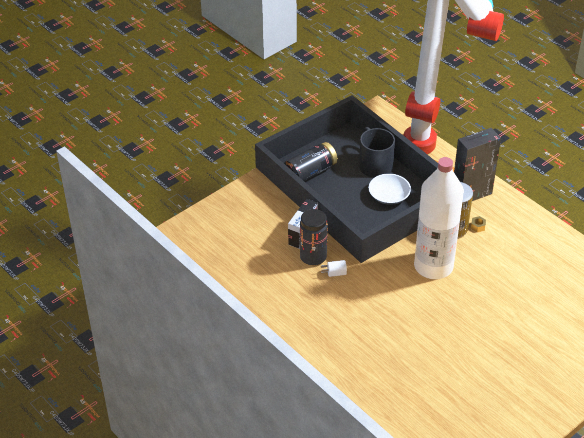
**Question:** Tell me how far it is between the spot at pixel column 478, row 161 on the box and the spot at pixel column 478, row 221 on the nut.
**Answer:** around 14 cm

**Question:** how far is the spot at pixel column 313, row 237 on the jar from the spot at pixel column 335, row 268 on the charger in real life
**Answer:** around 9 cm

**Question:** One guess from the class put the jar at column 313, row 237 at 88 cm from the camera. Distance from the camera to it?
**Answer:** around 260 cm

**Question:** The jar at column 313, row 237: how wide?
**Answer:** around 6 cm

